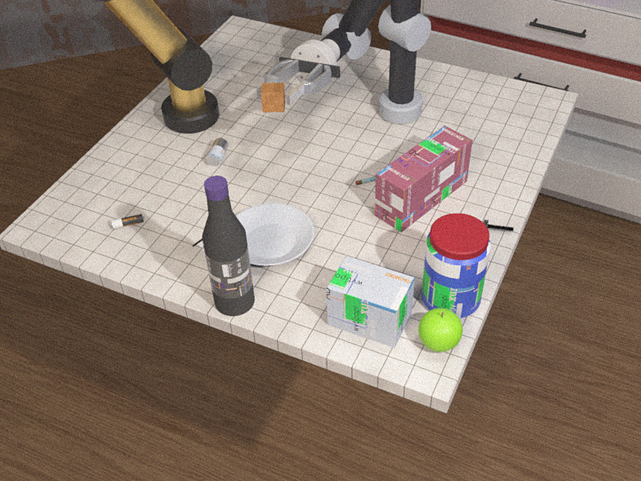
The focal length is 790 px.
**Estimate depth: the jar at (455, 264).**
About 1.057 m.

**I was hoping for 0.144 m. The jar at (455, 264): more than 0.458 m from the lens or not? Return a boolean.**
True

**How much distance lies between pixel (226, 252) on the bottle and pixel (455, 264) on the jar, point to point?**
About 0.307 m.

